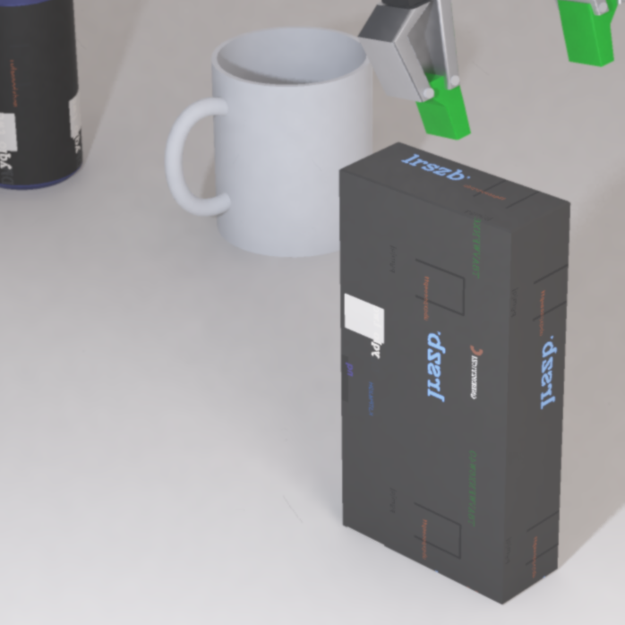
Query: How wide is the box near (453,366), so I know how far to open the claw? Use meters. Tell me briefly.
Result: Something like 0.1 metres.
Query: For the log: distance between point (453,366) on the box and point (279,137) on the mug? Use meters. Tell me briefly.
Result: 0.326 metres
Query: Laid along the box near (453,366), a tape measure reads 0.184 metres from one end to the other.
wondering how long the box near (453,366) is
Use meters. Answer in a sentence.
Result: It's 0.184 metres long.
